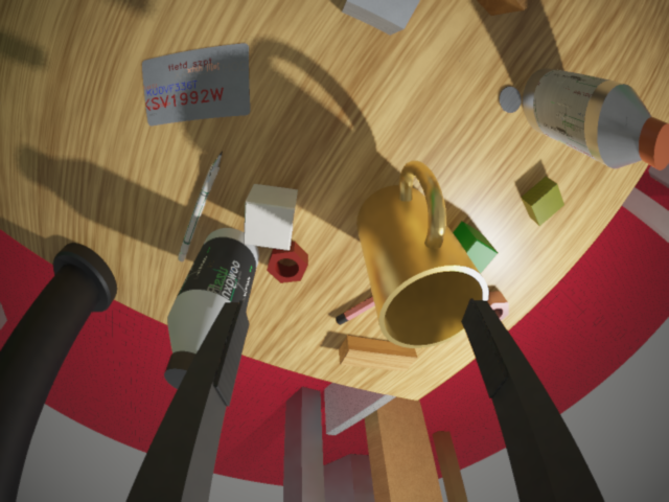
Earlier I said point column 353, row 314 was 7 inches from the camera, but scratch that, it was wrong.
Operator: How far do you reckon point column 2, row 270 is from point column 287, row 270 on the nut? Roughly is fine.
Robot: 89 inches
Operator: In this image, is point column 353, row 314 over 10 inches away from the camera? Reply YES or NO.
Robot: YES
